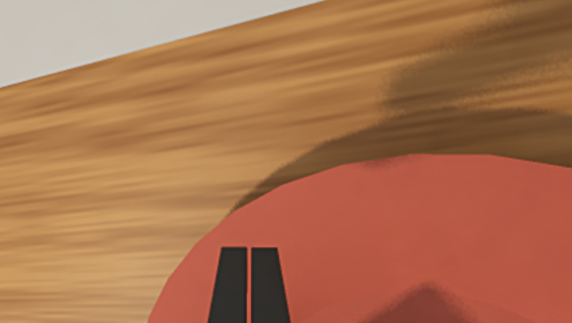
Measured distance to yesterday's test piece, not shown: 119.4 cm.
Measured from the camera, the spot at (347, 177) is 14.2 cm away.
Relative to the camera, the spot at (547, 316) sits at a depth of 14.7 cm.
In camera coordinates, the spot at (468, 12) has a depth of 14.3 cm.
